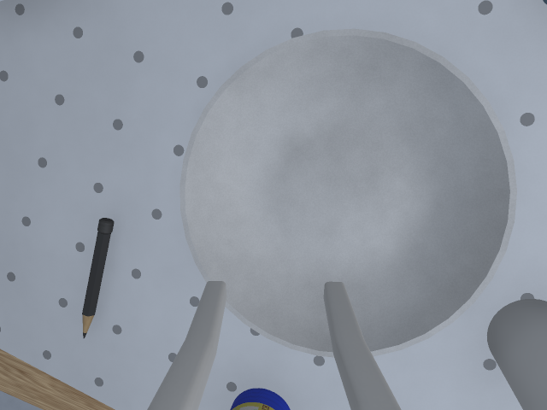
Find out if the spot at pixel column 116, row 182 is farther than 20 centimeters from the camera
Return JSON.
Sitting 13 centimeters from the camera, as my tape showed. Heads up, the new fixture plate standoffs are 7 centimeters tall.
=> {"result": false}
